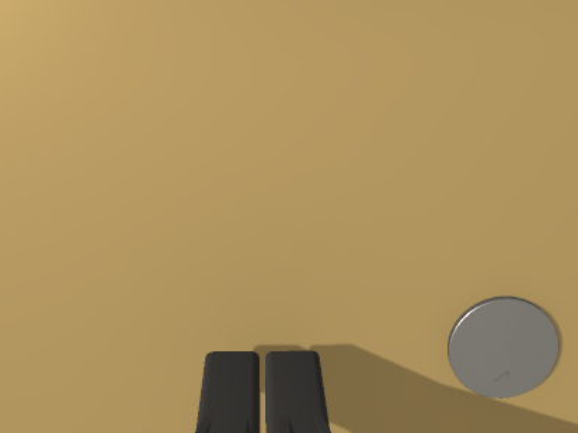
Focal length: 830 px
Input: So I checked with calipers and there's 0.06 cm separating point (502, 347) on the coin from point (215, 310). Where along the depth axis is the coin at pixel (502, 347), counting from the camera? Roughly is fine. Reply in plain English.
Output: I'd say 0.18 metres.
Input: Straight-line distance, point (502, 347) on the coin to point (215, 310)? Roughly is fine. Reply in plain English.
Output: It looks closer to 0.06 metres, so I'd double-check that 0.06 cm.
